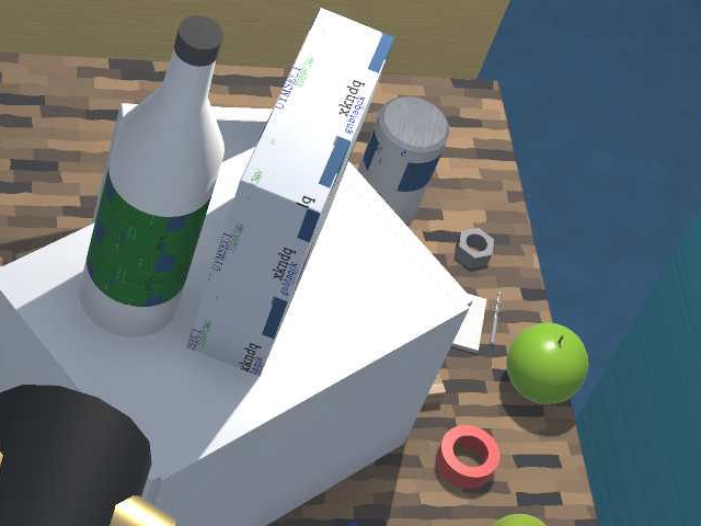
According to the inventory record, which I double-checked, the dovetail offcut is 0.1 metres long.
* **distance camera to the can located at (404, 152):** 2 metres.
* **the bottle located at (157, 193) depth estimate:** 1.5 metres.
